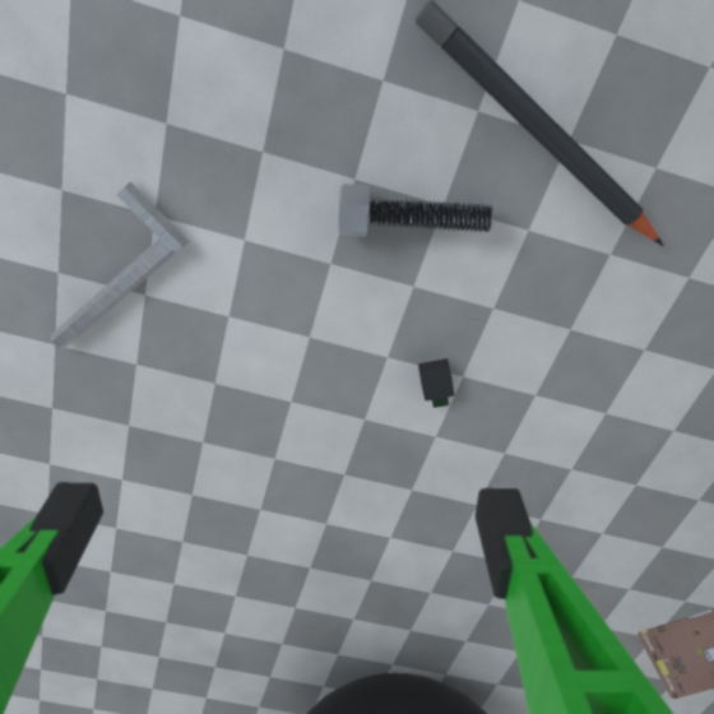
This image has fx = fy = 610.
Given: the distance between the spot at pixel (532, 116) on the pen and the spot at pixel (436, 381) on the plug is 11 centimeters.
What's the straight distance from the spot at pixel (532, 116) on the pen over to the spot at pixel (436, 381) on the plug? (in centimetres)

11 cm

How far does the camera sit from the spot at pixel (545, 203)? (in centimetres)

23 cm

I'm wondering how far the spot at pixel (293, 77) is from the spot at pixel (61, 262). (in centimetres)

11.7 cm

